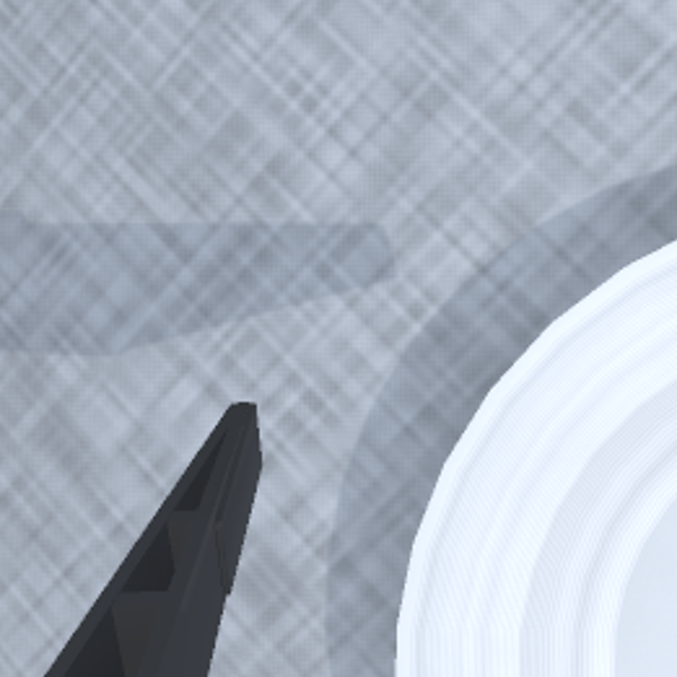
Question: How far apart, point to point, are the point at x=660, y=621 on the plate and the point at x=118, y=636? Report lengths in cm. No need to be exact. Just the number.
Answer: 15

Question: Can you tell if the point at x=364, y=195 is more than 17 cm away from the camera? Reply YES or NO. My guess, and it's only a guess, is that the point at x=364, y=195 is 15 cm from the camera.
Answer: YES

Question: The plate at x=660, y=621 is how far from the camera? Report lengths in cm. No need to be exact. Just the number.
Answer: 20

